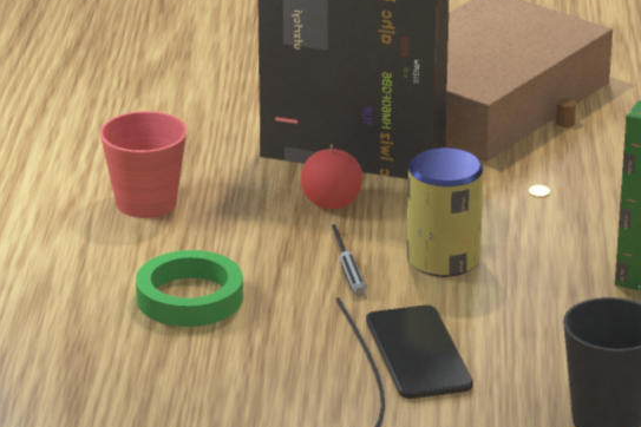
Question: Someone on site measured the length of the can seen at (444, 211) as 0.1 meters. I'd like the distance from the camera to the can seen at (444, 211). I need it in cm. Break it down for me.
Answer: Physical span = 10.0 cm (given)
Endpoints: (442, 276), (446, 149)
Span in pixels = sqrt((446 - 442)^2 + (276 - 149)^2) = 127 px
Focal length: about 2490 px
Distance from the camera = focal length * physical span / span in pixels = 2490 * 10.0 / 127 = 196.1 cm
